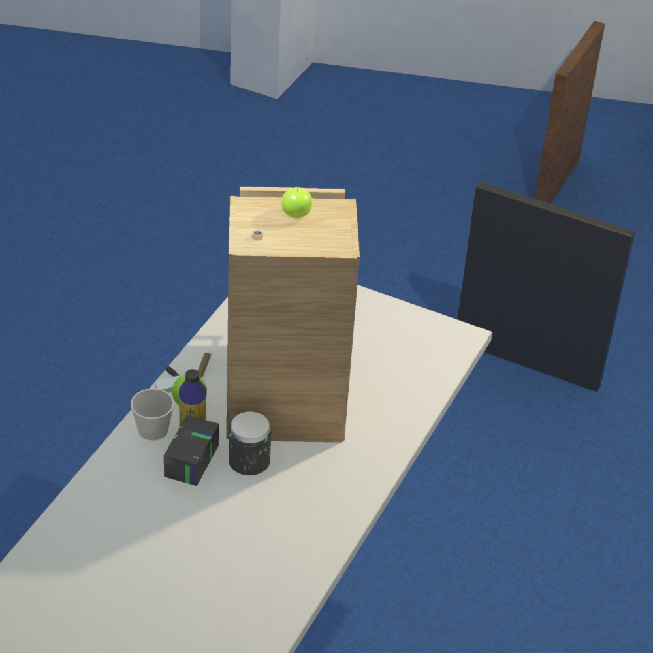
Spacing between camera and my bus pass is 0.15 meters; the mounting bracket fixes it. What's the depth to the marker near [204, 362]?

The distance from the camera to the marker near [204, 362] is 3.58 meters.

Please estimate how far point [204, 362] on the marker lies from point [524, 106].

Measured point to point, point [204, 362] on the marker and point [524, 106] are 2.83 meters apart.

